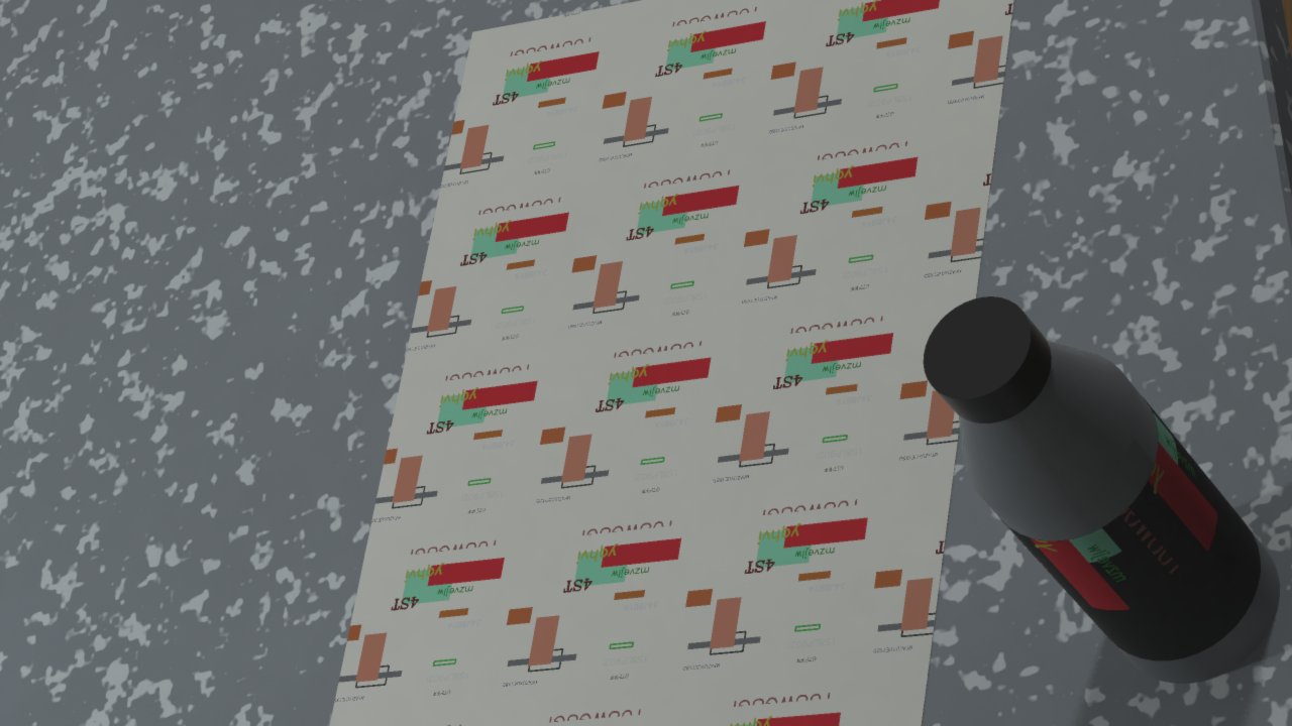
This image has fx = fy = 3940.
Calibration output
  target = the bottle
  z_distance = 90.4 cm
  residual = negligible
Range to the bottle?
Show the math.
Distance ≈ 90.4 cm, as given
Answer: 90.4 cm
